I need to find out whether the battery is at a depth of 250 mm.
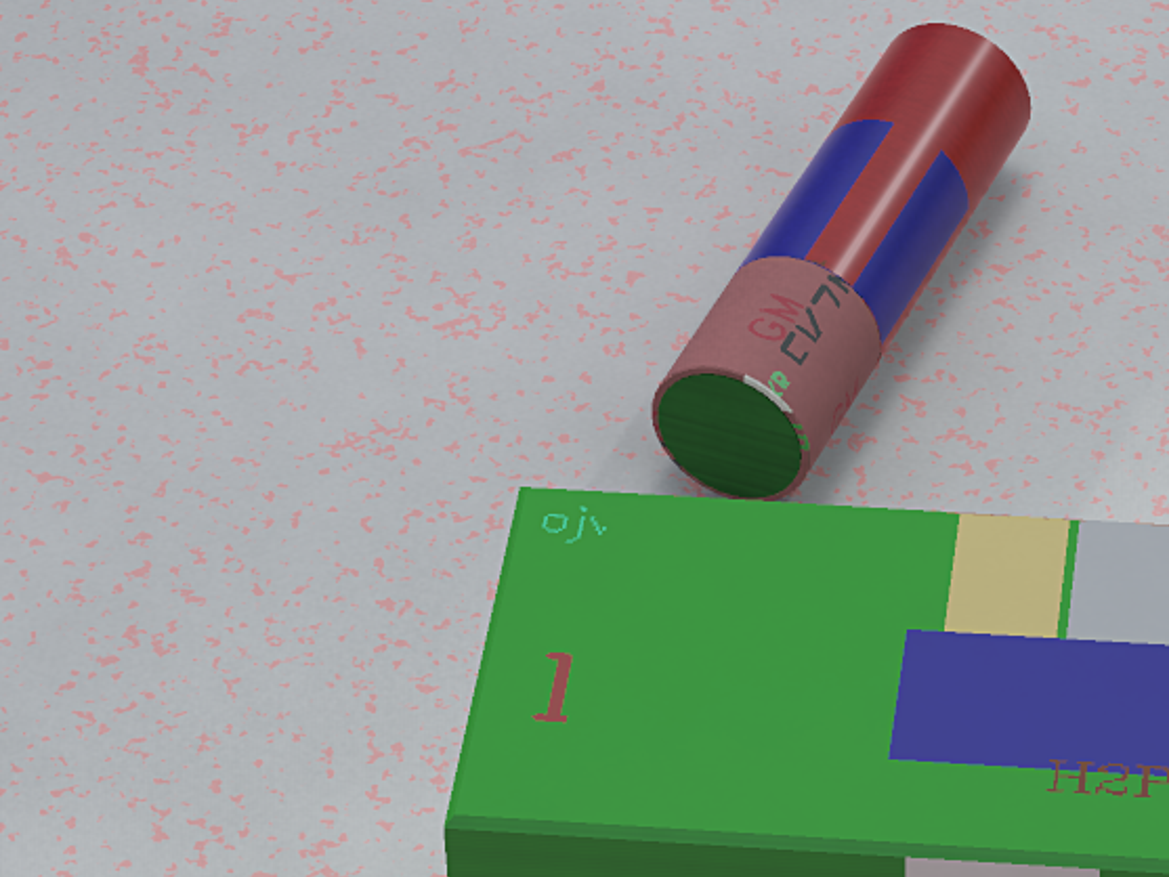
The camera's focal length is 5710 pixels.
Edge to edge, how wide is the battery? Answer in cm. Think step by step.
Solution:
Depth ≈ 61.8 cm
Edges: (775, 216), (911, 306)
Apparent span = √((911 − 775)² + (306 − 216)²) = 163 px
Real span = depth × apparent span / focal length = 61.8 × 163 / 5710 = 1.8 cm
